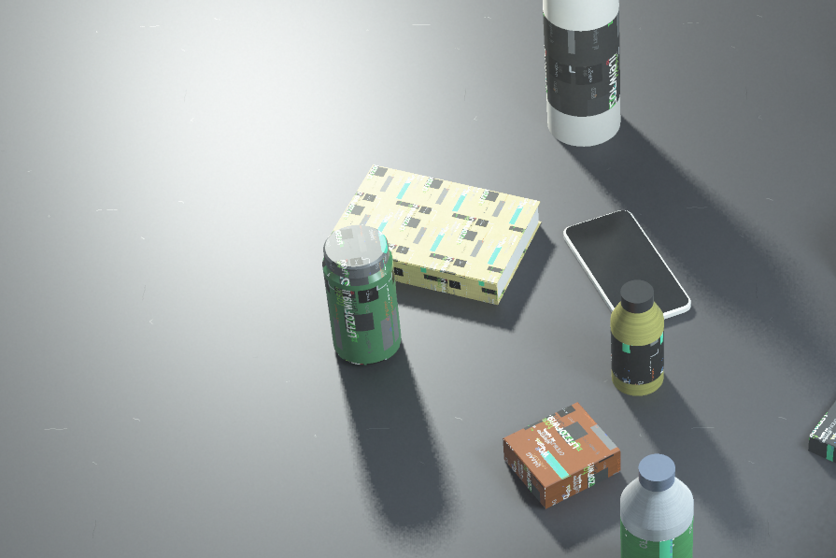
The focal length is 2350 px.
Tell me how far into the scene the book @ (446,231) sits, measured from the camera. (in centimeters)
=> 230
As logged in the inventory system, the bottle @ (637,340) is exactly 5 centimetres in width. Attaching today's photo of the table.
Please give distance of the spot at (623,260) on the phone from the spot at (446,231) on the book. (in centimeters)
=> 19
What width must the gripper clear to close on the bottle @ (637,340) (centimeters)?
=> 5
